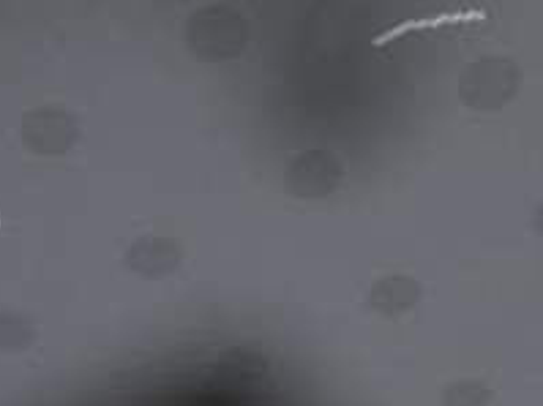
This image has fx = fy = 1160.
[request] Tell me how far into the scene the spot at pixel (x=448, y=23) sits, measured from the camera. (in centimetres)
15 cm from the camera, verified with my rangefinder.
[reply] 15 cm from the camera.
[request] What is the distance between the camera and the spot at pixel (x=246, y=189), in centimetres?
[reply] 16.1 cm.
